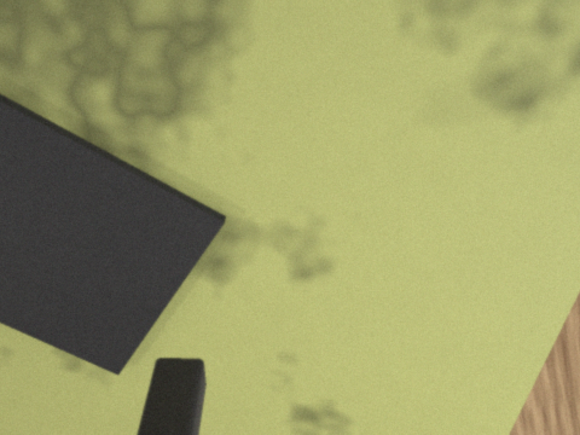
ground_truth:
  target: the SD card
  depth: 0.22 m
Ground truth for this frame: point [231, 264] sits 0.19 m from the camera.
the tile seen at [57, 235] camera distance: 0.18 m
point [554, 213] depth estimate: 0.18 m
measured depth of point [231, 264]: 0.19 m
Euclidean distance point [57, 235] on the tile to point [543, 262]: 0.15 m
